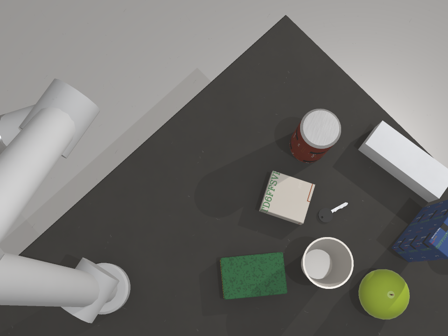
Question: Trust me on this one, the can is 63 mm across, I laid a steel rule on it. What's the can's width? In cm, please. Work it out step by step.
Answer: True span ≈ 6.3 cm, as given
Answer: 6.3 cm
